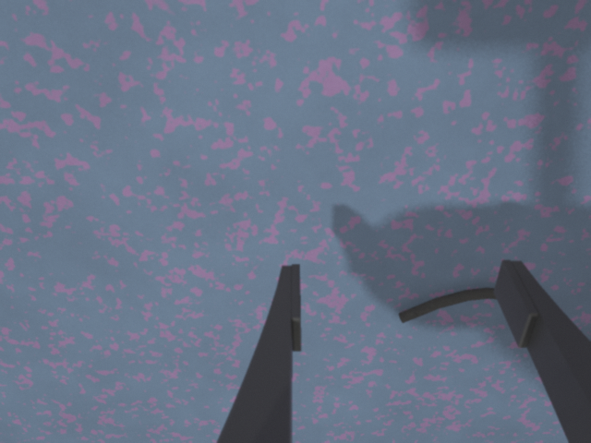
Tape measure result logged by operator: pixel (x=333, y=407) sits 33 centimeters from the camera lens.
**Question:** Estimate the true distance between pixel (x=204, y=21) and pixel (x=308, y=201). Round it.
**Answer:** Approx. 9 centimeters.

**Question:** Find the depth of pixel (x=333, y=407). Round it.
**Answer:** 33 centimeters.

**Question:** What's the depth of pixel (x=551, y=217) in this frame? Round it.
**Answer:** Approx. 24 centimeters.

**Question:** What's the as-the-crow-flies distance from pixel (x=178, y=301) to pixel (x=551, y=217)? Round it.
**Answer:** Approx. 19 centimeters.

